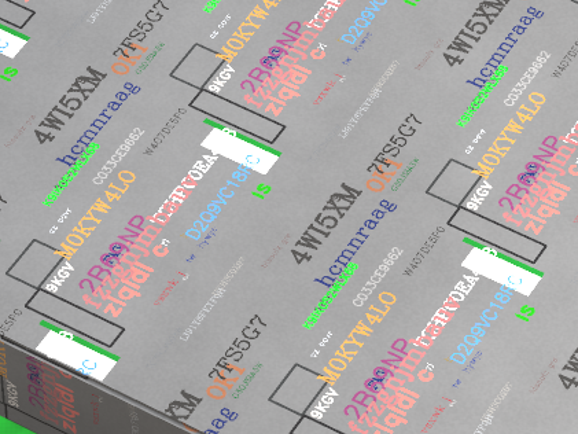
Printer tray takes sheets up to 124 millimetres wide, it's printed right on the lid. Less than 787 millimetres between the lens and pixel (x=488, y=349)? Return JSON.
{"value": false}
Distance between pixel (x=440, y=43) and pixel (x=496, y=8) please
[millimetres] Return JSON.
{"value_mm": 17}
